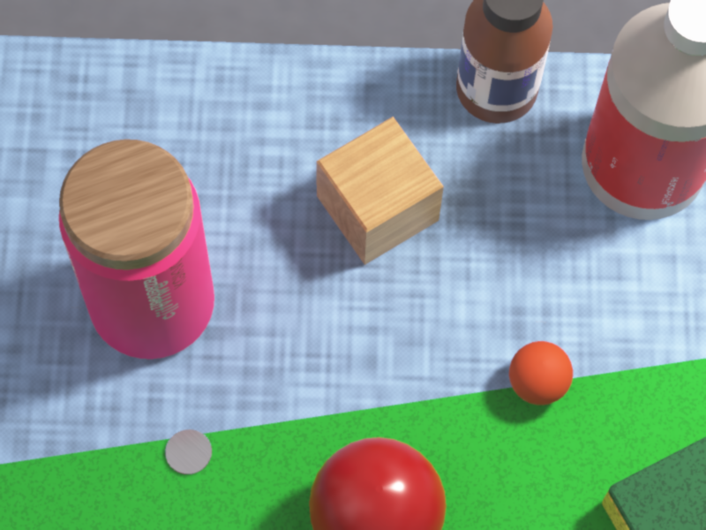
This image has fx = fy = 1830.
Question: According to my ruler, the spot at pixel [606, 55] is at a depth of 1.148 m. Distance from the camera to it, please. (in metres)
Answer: That's 1.148 m.

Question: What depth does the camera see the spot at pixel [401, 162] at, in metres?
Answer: The depth is 1.061 m.

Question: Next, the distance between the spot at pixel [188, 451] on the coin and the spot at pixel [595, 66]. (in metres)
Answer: I get 0.35 m.

